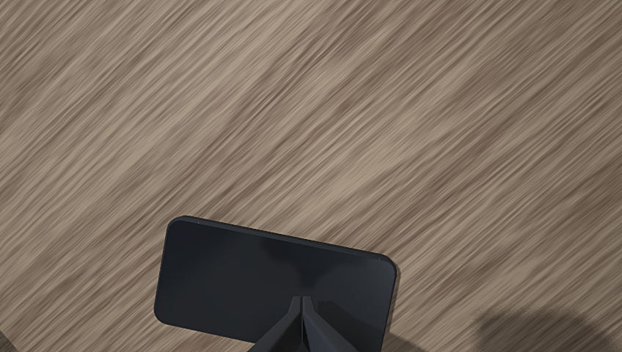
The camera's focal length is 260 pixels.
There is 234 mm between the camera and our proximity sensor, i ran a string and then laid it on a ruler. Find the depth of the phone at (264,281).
162 mm

